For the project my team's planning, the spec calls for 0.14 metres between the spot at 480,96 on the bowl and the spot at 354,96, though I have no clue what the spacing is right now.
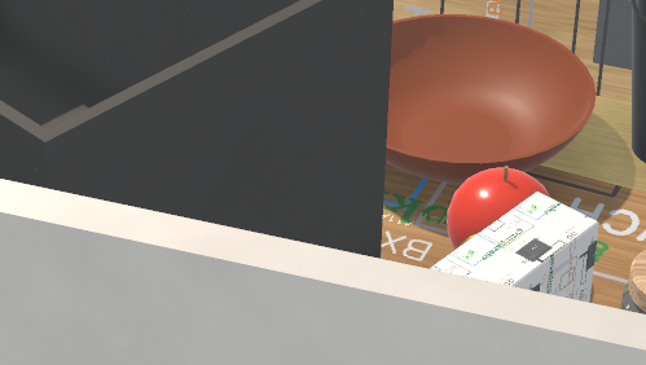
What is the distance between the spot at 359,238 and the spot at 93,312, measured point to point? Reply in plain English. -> The straight-line distance between the spot at 359,238 and the spot at 93,312 is 0.538 metres.
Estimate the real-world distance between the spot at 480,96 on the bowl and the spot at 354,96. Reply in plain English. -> A string stretched from the spot at 480,96 on the bowl to the spot at 354,96 would measure 0.264 metres.
